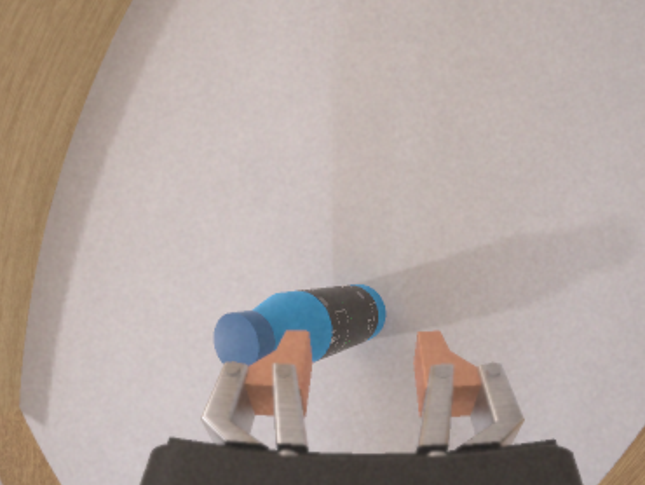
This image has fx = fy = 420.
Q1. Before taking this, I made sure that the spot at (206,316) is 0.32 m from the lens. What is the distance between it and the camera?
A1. 0.32 m

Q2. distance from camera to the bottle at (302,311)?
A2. 0.176 m

